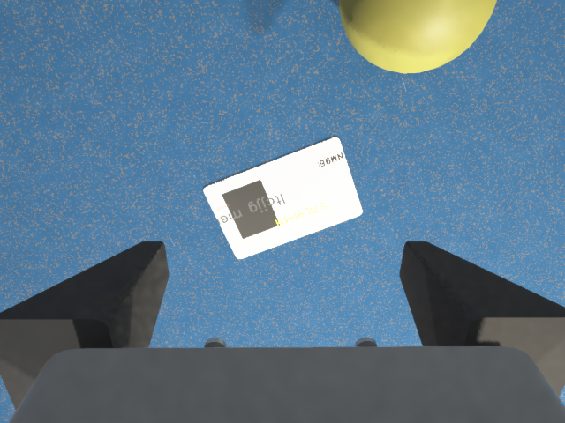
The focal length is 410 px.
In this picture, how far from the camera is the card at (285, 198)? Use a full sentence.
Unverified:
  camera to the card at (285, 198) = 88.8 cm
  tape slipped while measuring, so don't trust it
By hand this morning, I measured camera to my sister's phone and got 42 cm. Relative to the camera, the card at (285, 198) sits at a depth of 25.1 cm.
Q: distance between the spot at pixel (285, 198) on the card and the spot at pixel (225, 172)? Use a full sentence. Measured in 3D, the distance from the spot at pixel (285, 198) on the card to the spot at pixel (225, 172) is 4 cm.
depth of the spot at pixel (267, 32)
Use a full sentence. The spot at pixel (267, 32) is at a depth of 21.3 cm.
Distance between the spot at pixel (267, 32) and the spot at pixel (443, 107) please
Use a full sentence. Taking depth into account, the spot at pixel (267, 32) and the spot at pixel (443, 107) are 10.9 cm apart.
